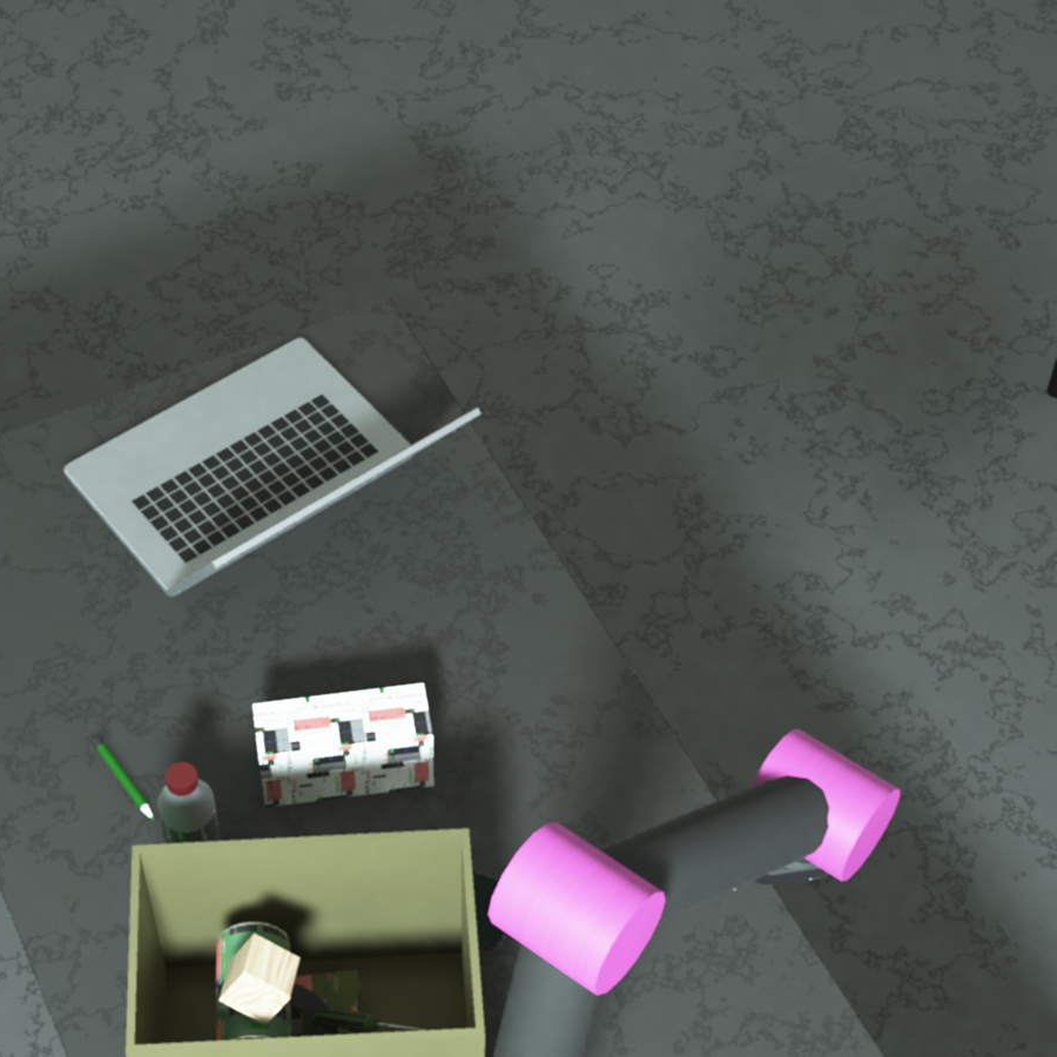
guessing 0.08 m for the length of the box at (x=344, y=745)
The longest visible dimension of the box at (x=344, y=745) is 0.17 m.
